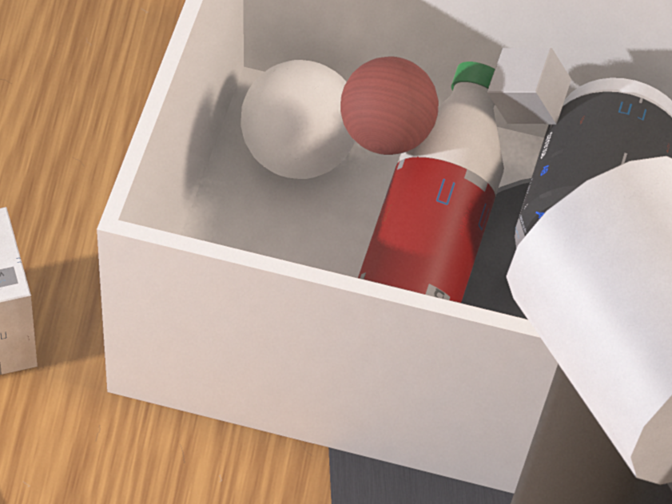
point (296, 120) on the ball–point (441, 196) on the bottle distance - 0.13 m
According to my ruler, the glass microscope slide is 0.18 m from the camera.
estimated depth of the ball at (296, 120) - 2.32 m
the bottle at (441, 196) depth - 2.22 m
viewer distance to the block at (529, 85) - 2.23 m
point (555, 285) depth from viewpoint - 1.61 m
